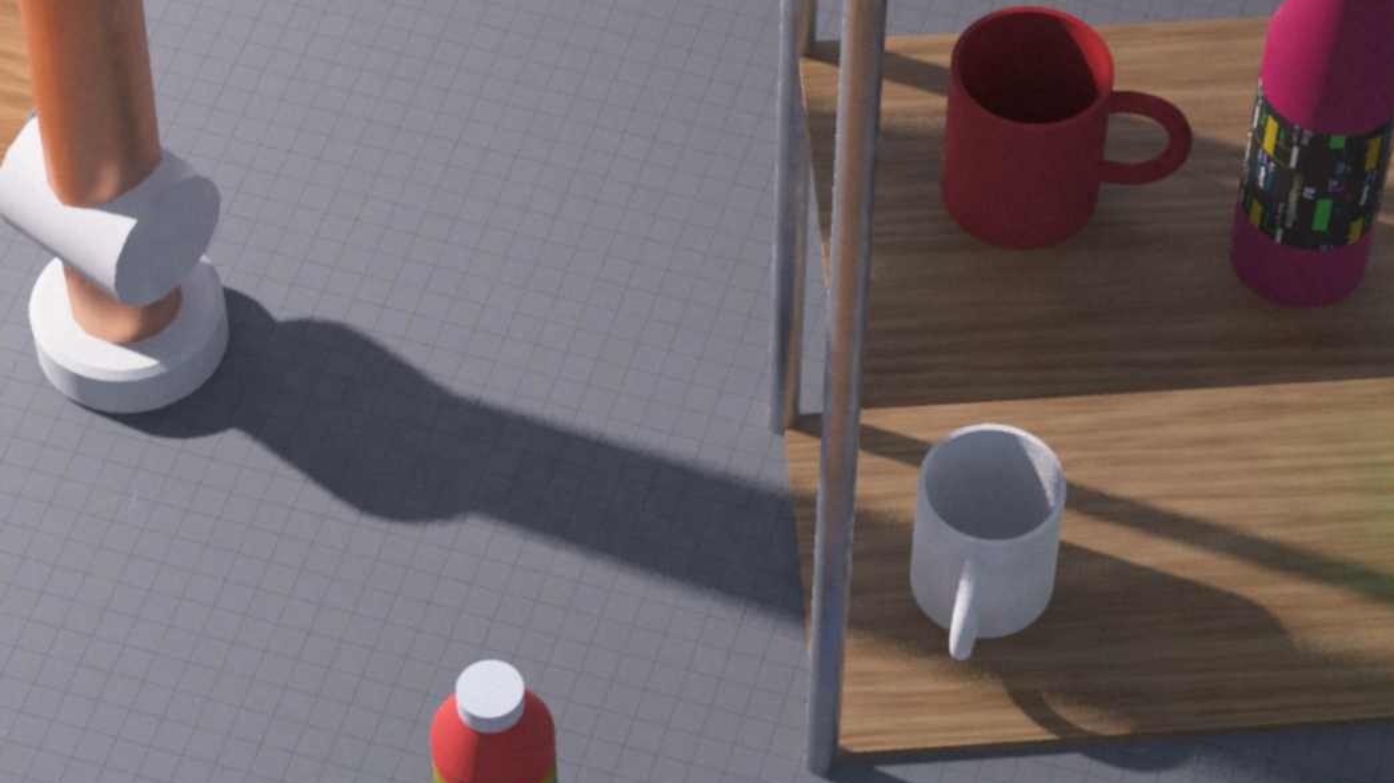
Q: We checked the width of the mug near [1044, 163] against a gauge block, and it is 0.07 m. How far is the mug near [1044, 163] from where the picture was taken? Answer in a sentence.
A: That's 1.3 m.
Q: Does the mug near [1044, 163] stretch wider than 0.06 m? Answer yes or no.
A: yes
